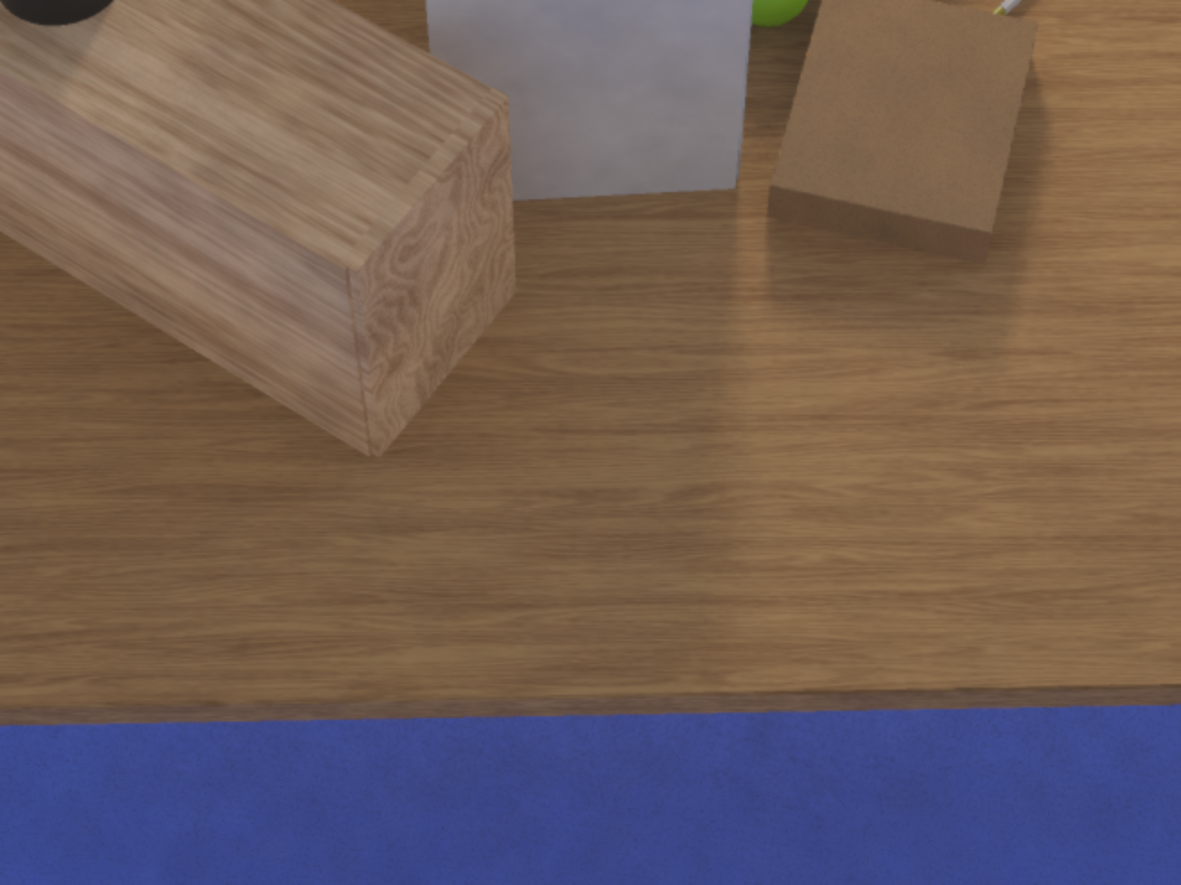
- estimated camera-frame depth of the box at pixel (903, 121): 6.6 feet.
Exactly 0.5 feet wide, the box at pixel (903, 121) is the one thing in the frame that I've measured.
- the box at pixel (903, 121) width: 0.5 feet.
